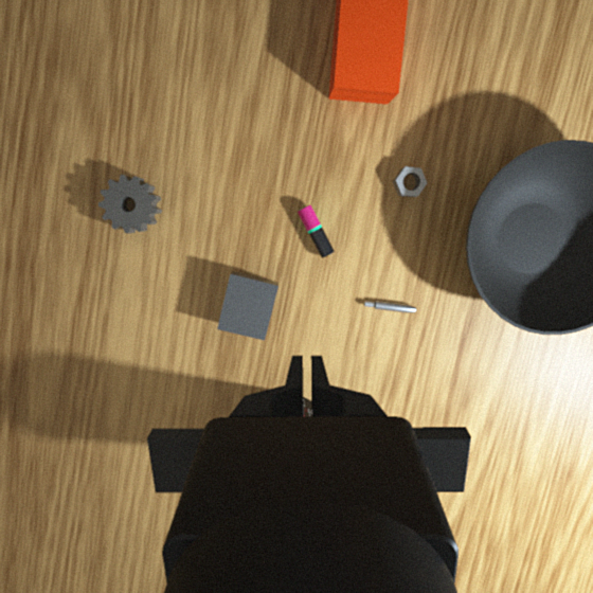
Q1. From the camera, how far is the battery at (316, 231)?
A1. 0.419 m

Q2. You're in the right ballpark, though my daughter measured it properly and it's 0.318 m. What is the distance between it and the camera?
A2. 0.318 m

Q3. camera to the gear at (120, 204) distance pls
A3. 0.305 m

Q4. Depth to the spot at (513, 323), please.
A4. 0.307 m

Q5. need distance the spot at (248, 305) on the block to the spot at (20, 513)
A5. 0.248 m

